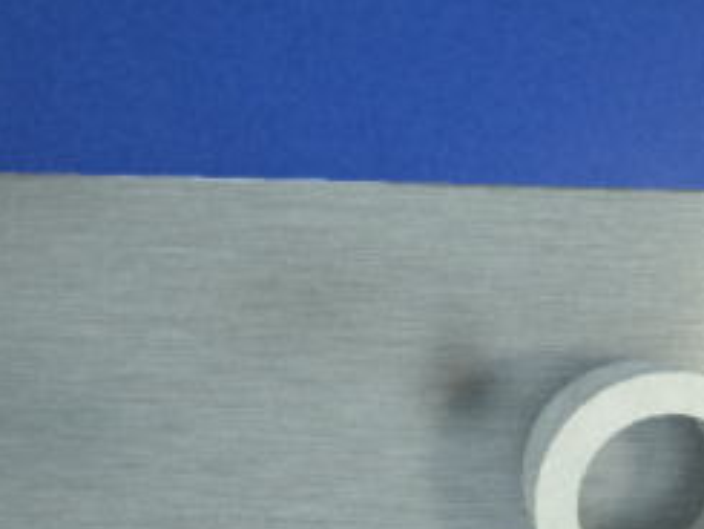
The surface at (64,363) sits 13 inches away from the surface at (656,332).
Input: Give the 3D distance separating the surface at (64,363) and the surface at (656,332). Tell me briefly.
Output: 13 inches
